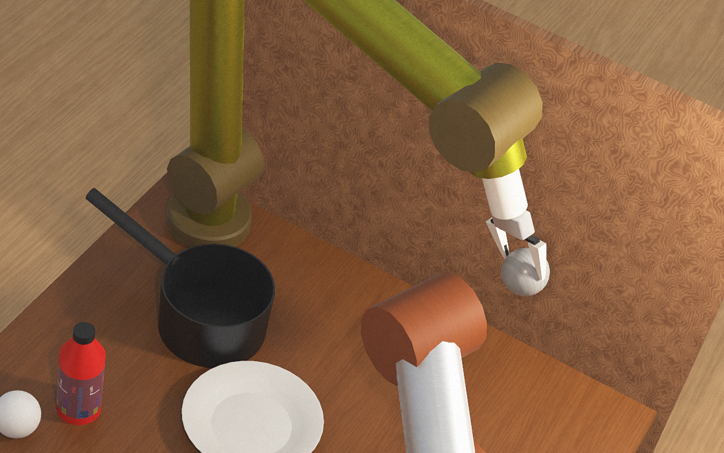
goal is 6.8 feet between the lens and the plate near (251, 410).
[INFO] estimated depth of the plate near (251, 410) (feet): 8.1
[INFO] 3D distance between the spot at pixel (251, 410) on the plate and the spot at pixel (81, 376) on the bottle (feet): 0.9
